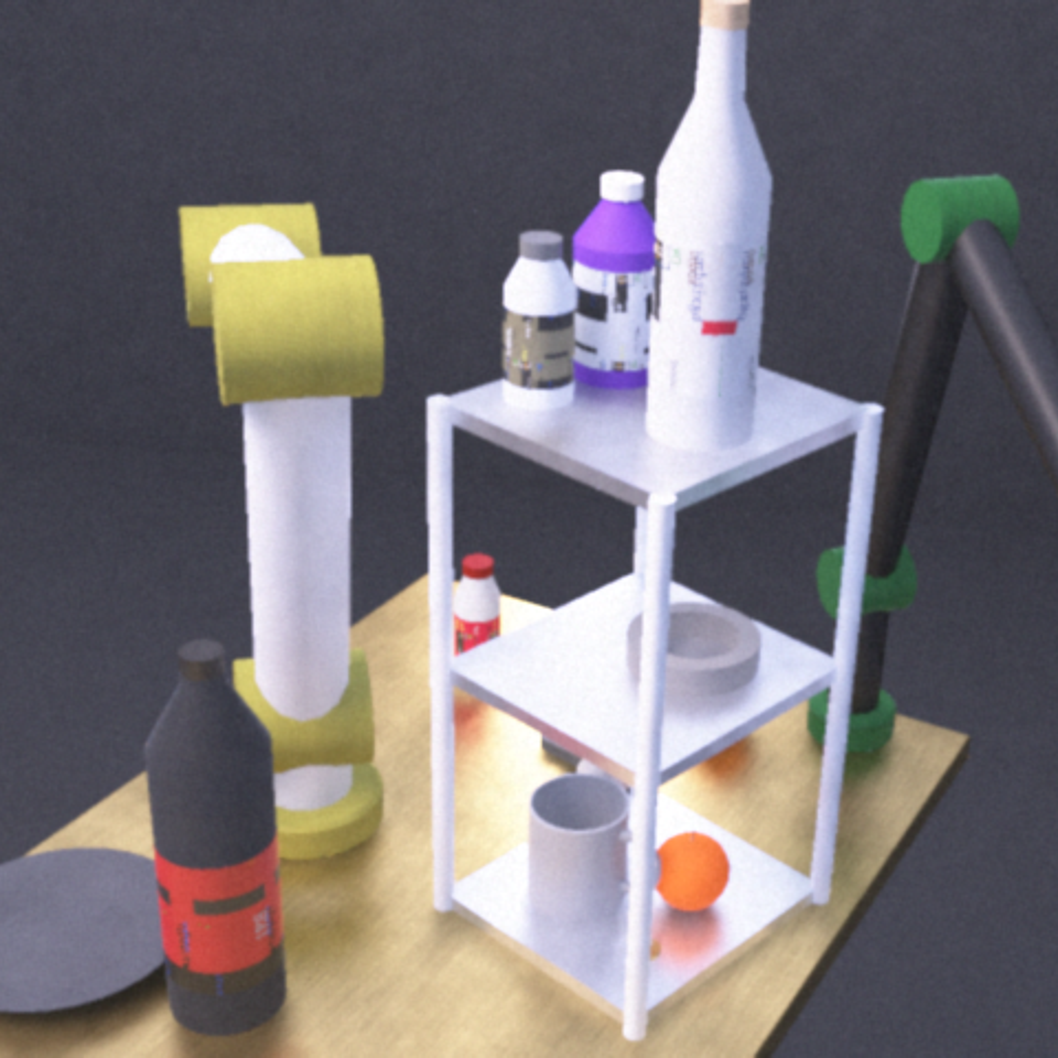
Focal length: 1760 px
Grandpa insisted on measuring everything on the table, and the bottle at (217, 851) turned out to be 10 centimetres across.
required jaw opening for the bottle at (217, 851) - 10 centimetres
